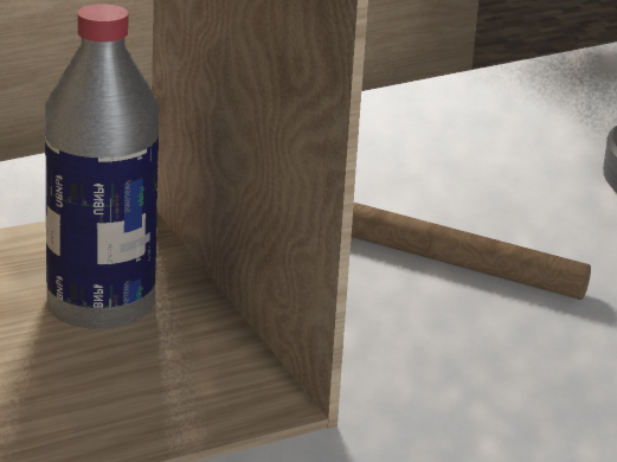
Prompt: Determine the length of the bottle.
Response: That's around 203 millimeters.

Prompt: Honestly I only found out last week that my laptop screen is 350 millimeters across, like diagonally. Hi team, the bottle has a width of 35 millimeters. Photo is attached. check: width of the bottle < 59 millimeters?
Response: yes

